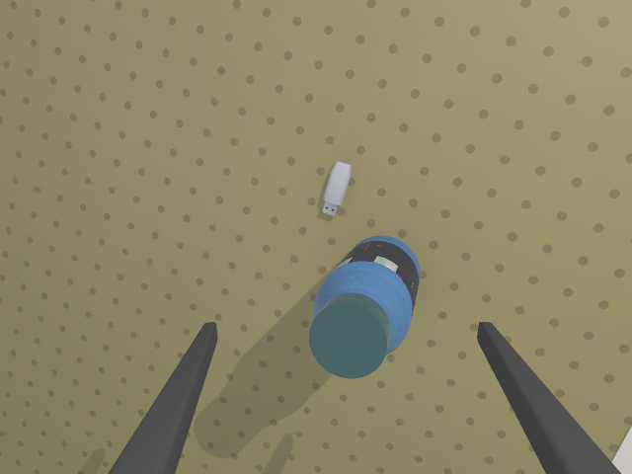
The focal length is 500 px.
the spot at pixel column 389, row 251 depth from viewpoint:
25 centimetres
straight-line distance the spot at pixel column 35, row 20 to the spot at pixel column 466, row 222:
28 centimetres
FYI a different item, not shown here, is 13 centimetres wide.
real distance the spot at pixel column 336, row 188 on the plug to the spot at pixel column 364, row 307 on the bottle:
10 centimetres
